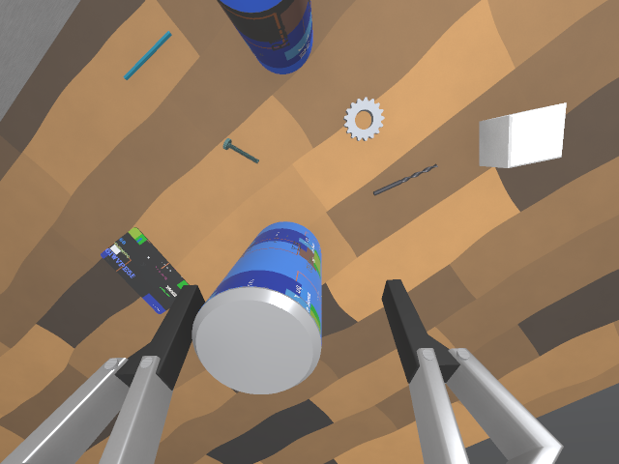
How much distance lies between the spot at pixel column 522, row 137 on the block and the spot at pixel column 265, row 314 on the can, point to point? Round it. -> 20 cm.
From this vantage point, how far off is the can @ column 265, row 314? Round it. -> 11 cm.
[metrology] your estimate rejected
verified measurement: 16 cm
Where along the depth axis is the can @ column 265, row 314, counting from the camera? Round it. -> 16 cm.
